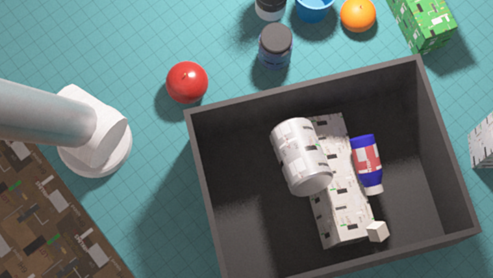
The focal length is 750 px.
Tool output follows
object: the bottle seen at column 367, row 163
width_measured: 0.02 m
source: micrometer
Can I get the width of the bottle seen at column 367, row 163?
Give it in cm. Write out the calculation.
Physical size ~ 2.0 cm (given)
There's nothing to calculate: the width is 2.0 cm.
